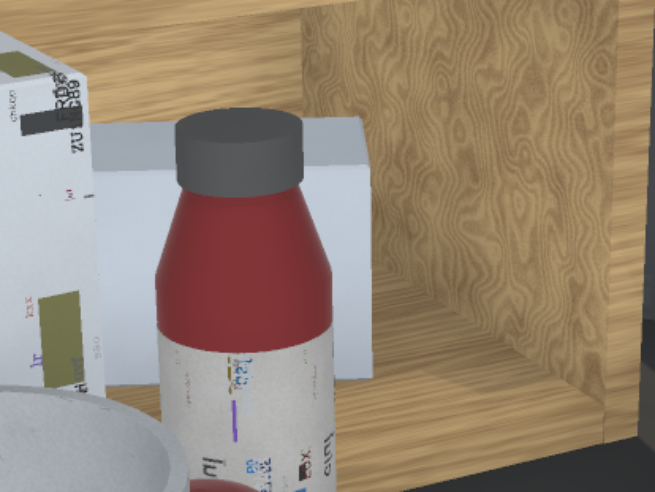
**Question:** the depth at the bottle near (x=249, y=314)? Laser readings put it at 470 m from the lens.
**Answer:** Roughly 470 millimetres. The 470 m figure must have the wrong number or unit.

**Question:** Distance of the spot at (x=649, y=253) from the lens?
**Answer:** Approx. 674 millimetres

